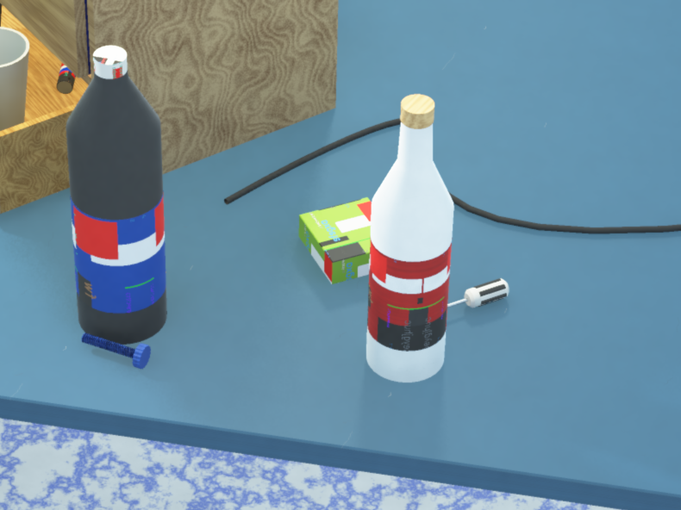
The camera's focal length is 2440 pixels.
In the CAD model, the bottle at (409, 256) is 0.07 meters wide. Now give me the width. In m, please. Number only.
0.07
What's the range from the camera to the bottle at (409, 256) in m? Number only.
2.13
